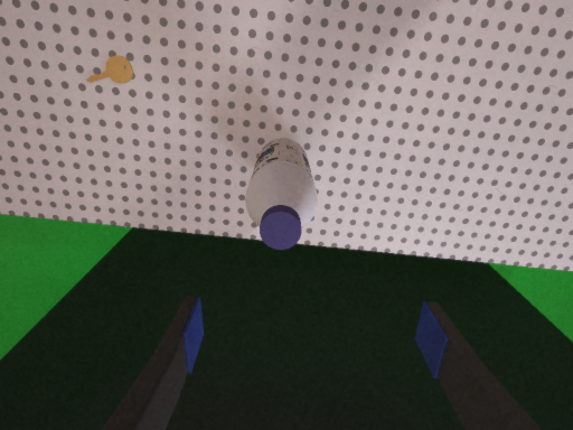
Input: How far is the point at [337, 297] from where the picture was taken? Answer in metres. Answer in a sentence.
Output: The depth at the point at [337, 297] is 0.874 m.
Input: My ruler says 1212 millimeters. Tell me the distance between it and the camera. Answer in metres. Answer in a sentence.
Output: The z-distance from the camera to the point at [337, 297] is 1.212 m.
